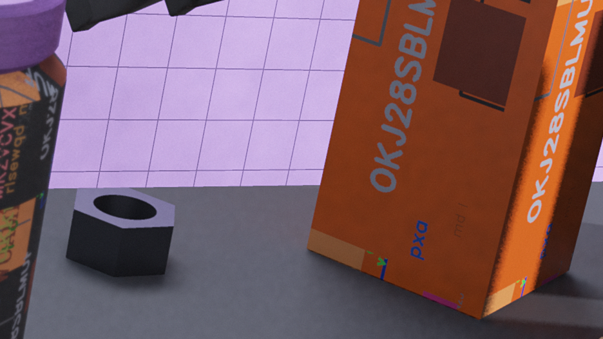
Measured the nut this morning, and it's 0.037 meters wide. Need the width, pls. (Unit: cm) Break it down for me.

Actual size = 3.7 cm, as given
So the width is 3.7 cm.
